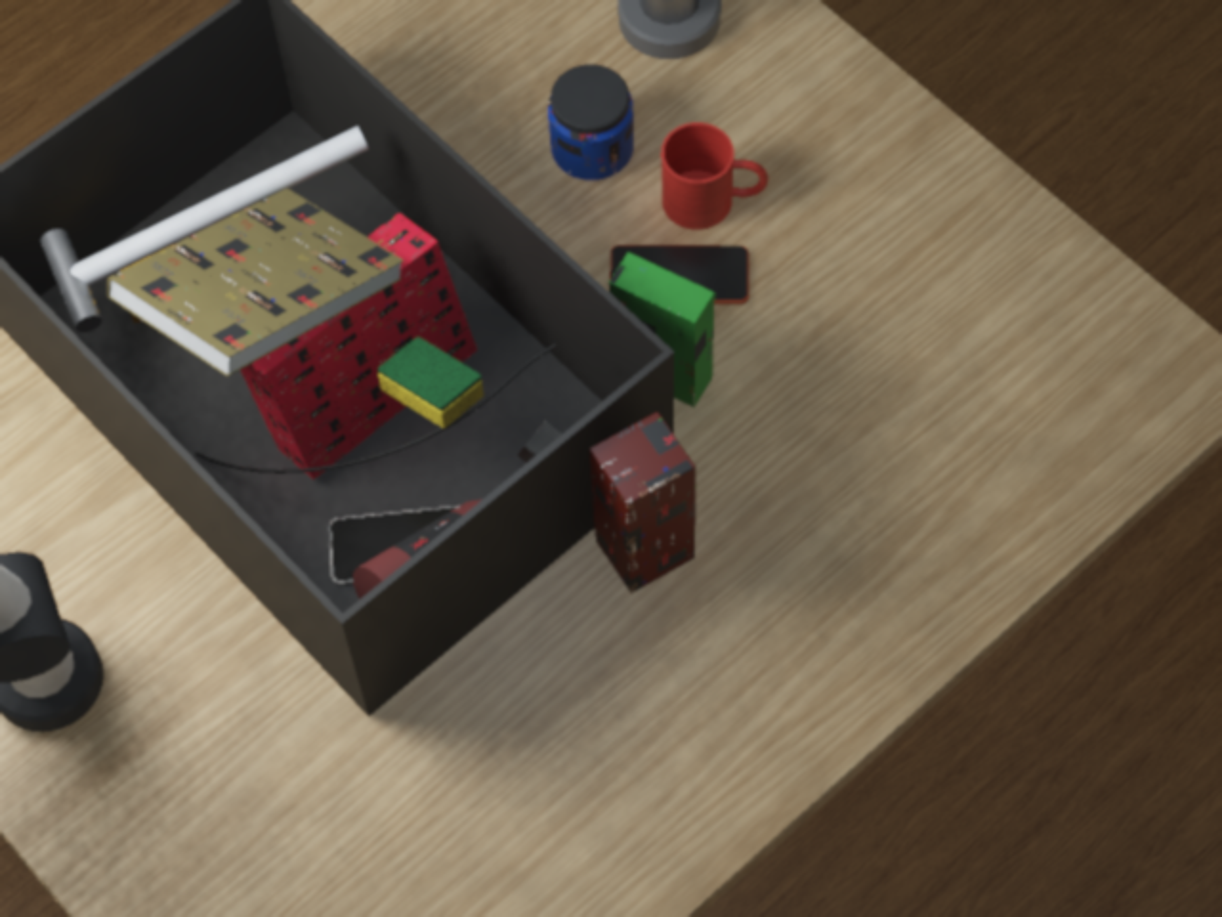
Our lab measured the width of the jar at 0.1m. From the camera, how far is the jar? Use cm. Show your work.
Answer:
Physical size = 10.0 cm (as stated)
Opposite edges: (548, 123), (632, 123)
Size in pixels = 632 − 548 = 84 px
Focal length ≈ 2540 px
Depth = focal length × physical size / size in pixels = 2540 × 10.0 / 84 = 302.4 cm
